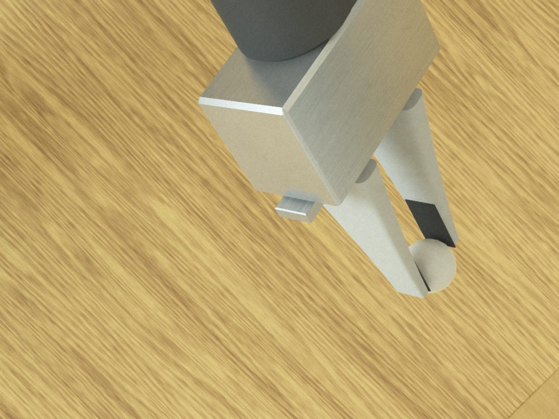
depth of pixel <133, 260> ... 863 mm.
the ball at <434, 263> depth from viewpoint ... 520 mm.
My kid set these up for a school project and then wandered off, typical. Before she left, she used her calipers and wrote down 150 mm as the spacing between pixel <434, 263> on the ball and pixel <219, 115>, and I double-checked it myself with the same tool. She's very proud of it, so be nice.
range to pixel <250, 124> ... 416 mm.
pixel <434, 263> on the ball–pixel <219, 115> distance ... 150 mm.
